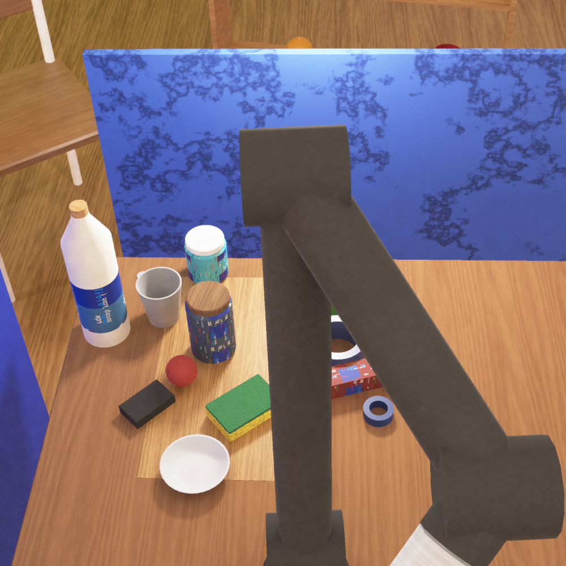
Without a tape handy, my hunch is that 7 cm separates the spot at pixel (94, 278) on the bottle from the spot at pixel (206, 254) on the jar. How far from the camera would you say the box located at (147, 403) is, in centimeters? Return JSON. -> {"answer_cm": 169}
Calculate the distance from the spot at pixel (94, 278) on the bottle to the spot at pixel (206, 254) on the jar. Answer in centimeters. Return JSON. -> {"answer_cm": 25}
